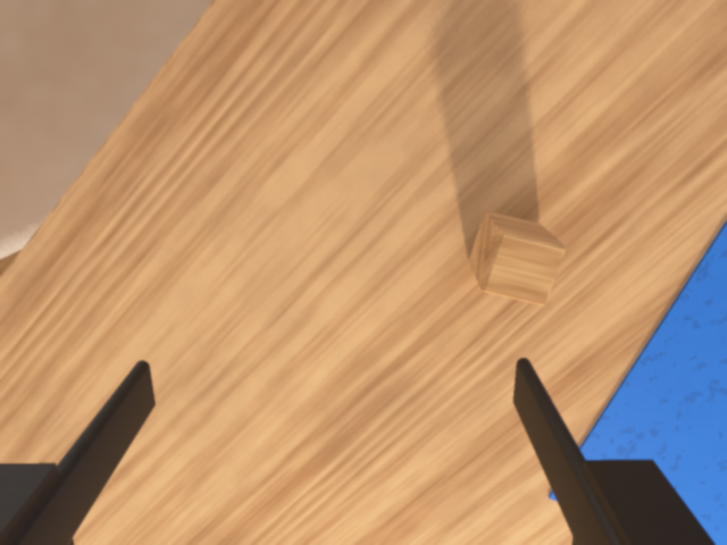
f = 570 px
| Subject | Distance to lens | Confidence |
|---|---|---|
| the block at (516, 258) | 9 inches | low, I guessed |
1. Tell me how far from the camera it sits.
11 inches.
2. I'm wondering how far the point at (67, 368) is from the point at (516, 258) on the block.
11 inches.
